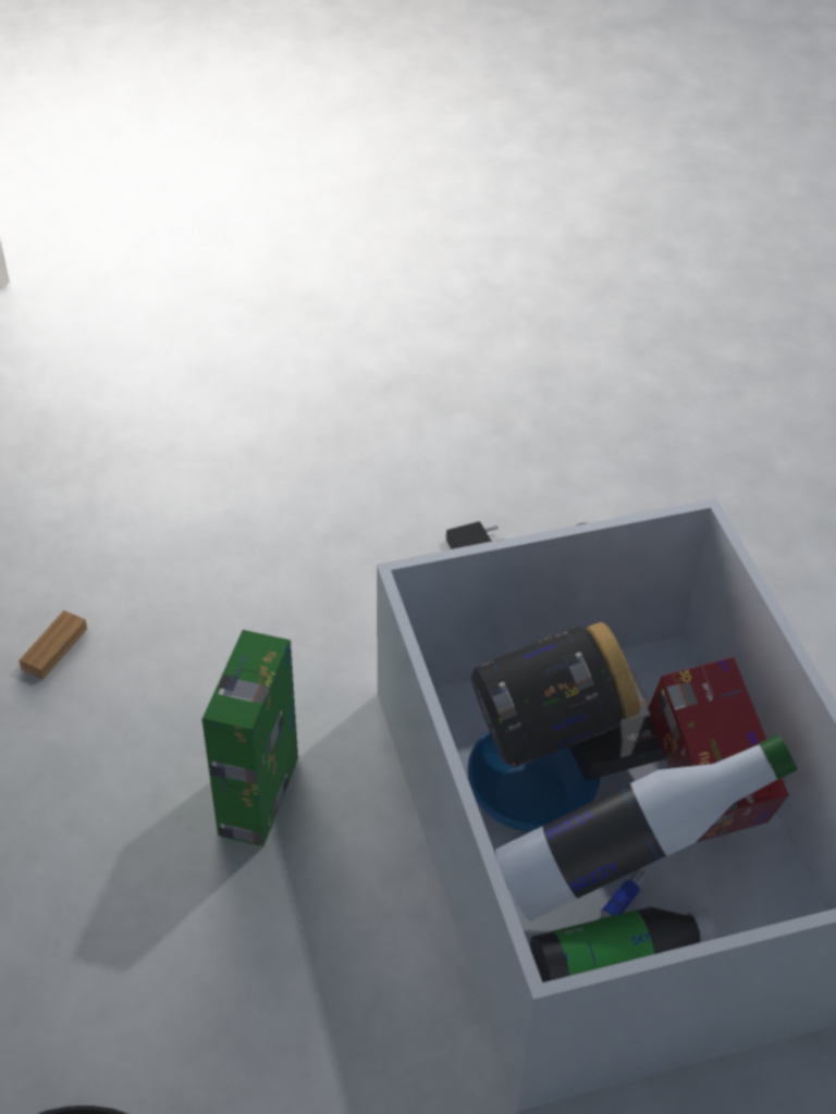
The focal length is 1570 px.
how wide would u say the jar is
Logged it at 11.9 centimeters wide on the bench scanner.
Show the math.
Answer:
True span: about 11.9 cm, as given
There's nothing to calculate: the width is 11.9 cm.
